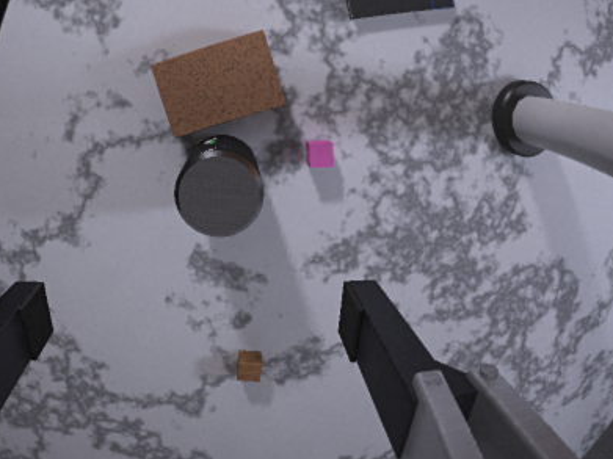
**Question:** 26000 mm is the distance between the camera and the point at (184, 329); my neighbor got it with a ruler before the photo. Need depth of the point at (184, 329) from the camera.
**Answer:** I think there's been a mix-up: it looks like 515 mm, not 26000 mm.

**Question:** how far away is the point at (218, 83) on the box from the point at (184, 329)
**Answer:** Roughly 292 mm in a straight line.

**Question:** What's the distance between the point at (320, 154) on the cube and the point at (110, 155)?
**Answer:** Approximately 220 mm.

